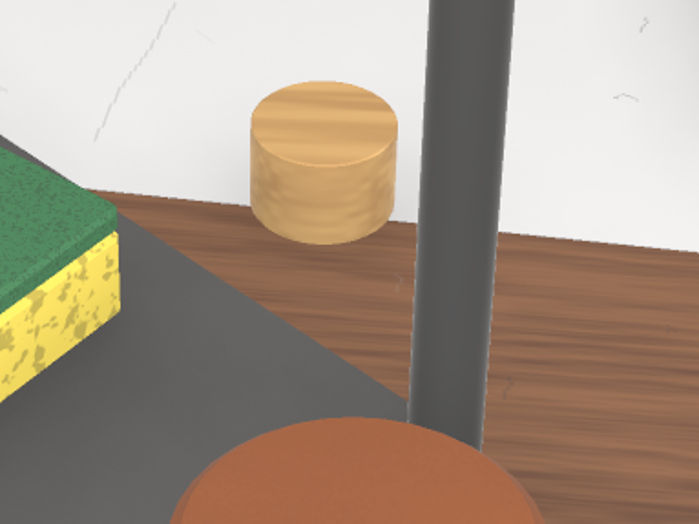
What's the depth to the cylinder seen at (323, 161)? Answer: 614 millimeters
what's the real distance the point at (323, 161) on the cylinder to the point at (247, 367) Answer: 66 millimeters
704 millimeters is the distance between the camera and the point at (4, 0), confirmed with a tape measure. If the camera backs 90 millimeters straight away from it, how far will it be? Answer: 794 millimeters
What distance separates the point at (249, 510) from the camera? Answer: 398 millimeters
